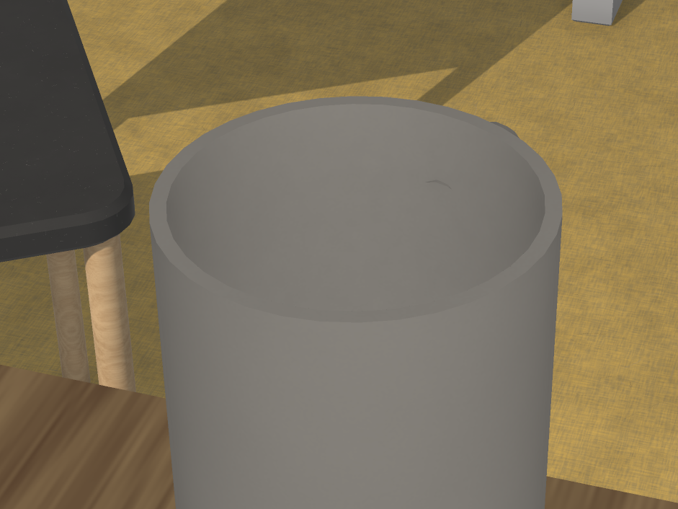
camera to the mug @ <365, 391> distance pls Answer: approximately 29.9 cm
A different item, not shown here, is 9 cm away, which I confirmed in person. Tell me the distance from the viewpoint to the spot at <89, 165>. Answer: approximately 137.5 cm
